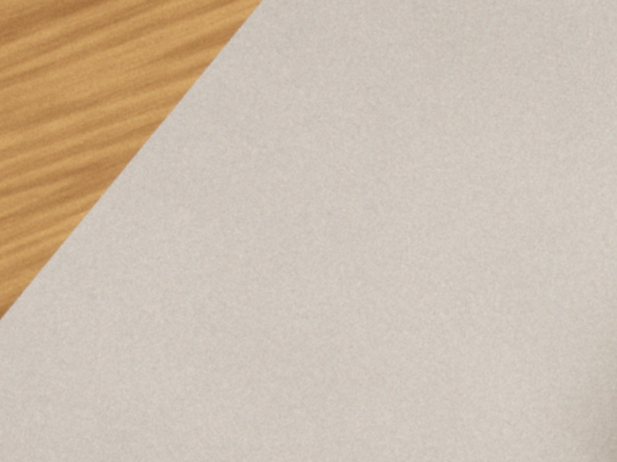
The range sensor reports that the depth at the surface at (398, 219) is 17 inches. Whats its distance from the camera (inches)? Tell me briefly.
Depth: 17 inches.
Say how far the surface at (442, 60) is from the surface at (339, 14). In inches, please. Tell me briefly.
I get 0.5 inches.
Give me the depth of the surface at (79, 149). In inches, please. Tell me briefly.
The camera is 39.9 inches from the surface at (79, 149).
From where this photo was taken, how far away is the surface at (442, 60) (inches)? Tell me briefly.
17.5 inches.
